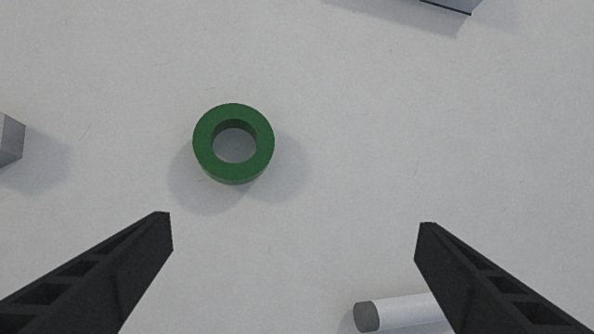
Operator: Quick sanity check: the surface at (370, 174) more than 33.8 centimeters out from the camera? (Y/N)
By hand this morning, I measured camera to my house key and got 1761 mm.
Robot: N.
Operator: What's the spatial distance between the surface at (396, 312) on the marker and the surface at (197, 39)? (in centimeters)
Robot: 24.6 centimeters.
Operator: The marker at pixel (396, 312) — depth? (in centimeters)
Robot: 20.8 centimeters.
